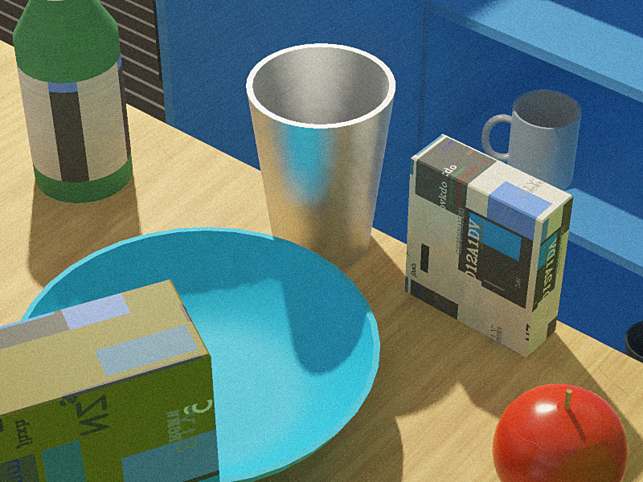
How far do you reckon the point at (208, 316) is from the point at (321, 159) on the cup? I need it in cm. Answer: Approx. 10.1 cm
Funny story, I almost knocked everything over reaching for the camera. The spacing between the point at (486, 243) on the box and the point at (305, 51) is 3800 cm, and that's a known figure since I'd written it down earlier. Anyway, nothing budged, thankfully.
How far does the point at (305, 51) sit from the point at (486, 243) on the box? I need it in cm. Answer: 3800 cm can't be right. It looks like about 14.5 cm.
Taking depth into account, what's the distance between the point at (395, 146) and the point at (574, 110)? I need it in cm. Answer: Approx. 23.6 cm
